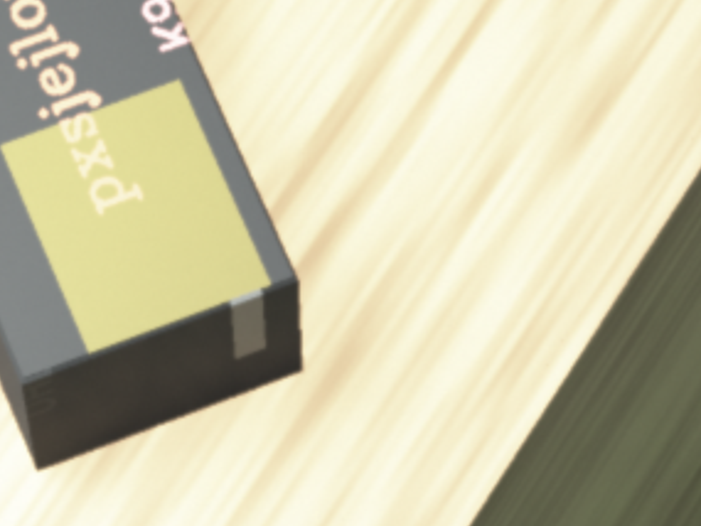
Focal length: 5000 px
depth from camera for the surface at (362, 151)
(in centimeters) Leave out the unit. 91.3
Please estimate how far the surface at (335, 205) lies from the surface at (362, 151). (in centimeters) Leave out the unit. 1.2
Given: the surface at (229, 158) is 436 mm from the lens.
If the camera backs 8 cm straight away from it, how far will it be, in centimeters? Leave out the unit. 51.6
